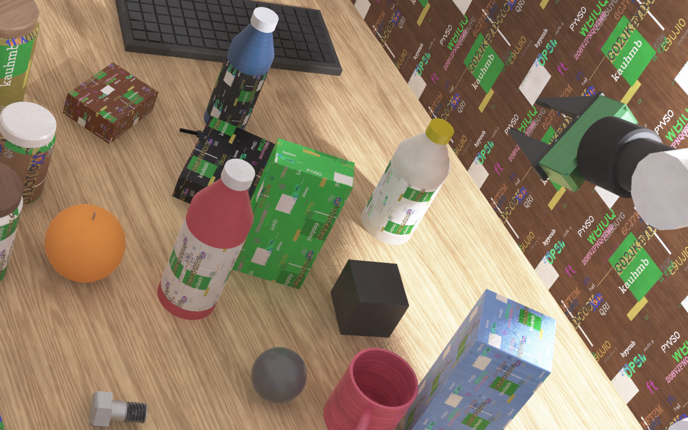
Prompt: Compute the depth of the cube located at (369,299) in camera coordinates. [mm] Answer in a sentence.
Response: The camera is separated from the cube located at (369,299) by 1203 mm.

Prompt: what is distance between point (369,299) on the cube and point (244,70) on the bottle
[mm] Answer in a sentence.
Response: A straight line from point (369,299) on the cube to point (244,70) on the bottle would be 317 mm long.

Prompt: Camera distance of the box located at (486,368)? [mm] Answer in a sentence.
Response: The depth of the box located at (486,368) is 1057 mm.

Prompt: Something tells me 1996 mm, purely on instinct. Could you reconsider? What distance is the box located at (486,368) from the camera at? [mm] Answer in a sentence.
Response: Relative to the camera, the box located at (486,368) sits at a depth of 1057 mm.

